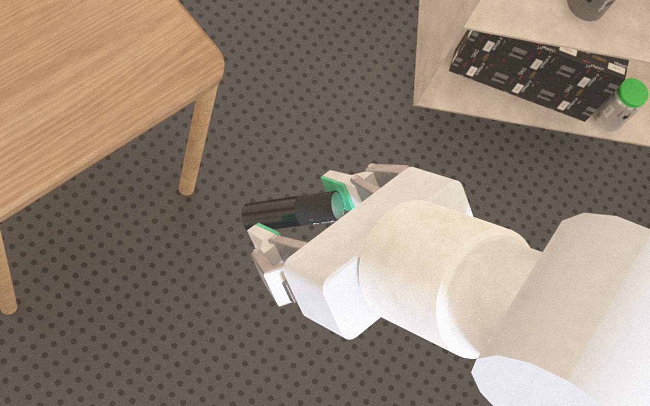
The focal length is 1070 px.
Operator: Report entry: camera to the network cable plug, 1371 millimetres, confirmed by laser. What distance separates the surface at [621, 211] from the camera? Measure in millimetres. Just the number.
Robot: 2140
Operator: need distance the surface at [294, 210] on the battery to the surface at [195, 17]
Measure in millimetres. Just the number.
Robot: 1454
